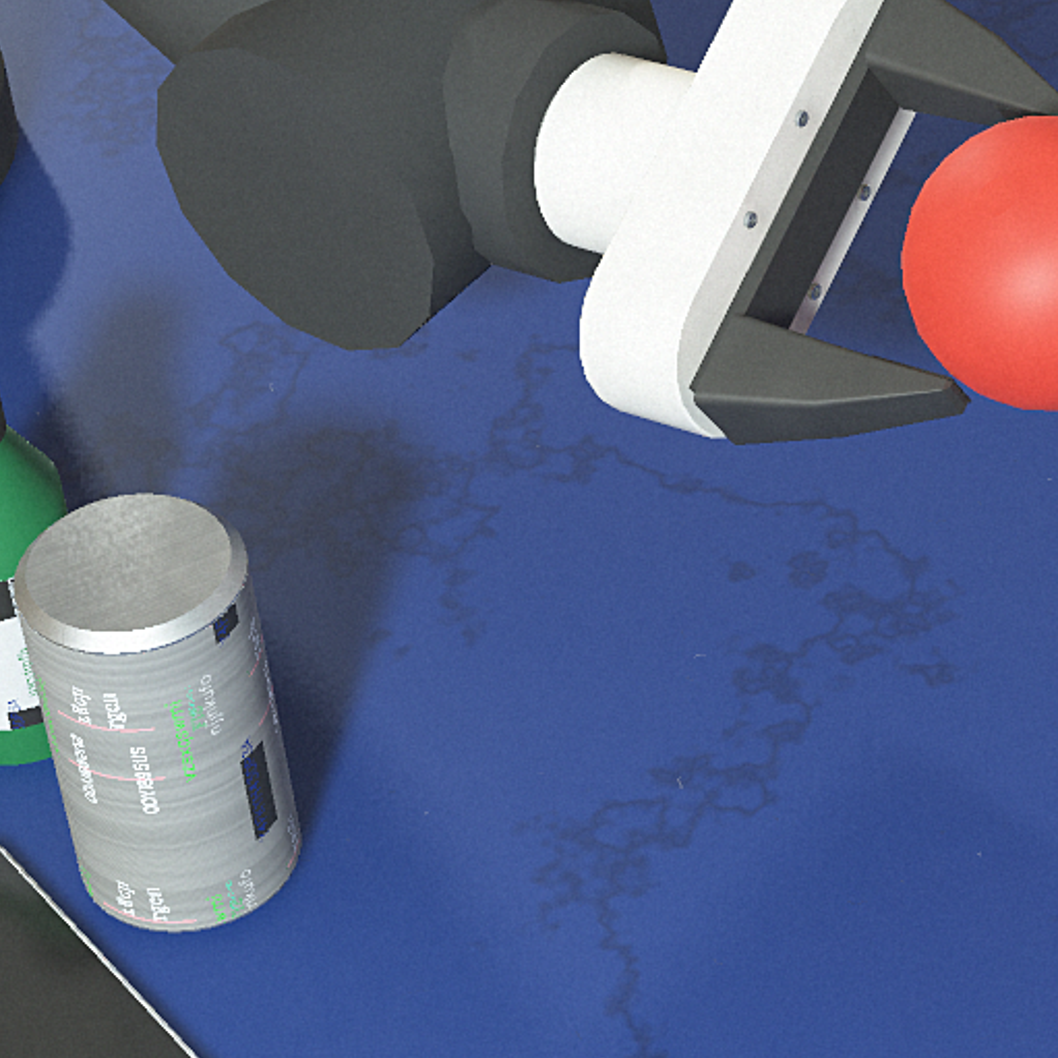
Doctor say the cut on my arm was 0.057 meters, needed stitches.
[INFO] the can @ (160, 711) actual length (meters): 0.13
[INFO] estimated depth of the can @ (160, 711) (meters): 1.35
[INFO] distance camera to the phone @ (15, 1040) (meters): 1.38
